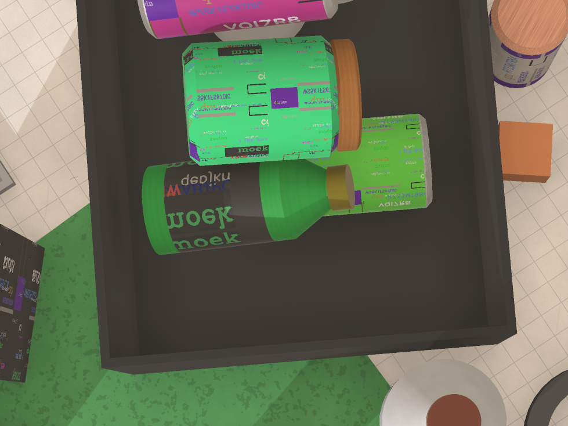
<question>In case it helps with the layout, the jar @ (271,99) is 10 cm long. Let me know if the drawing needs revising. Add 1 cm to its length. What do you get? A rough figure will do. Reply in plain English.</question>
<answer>That would be 11 cm.</answer>
